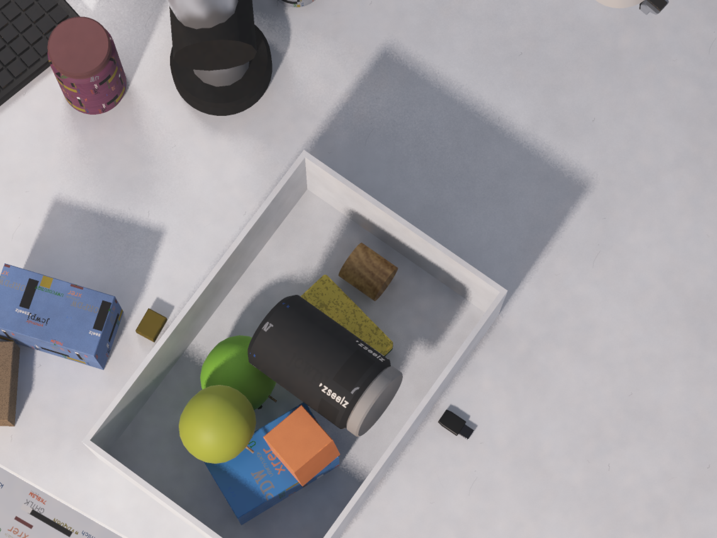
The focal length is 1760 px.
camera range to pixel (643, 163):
1.97 meters
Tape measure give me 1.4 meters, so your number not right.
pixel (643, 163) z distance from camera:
1.4 meters
